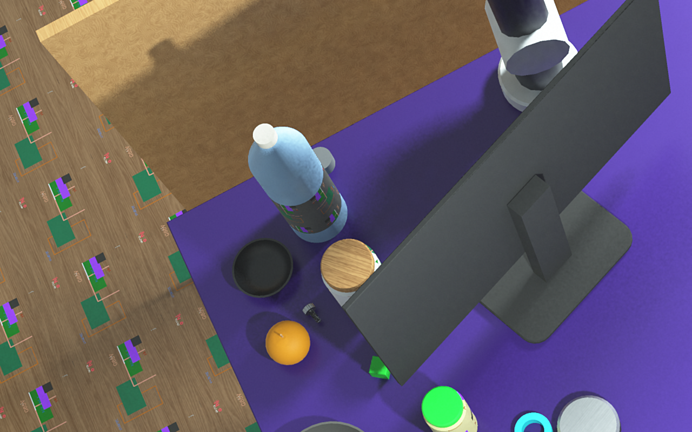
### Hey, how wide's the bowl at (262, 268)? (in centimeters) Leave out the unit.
9

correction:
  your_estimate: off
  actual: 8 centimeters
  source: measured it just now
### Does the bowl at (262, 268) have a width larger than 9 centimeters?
no

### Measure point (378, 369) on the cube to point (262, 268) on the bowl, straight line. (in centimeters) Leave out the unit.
22

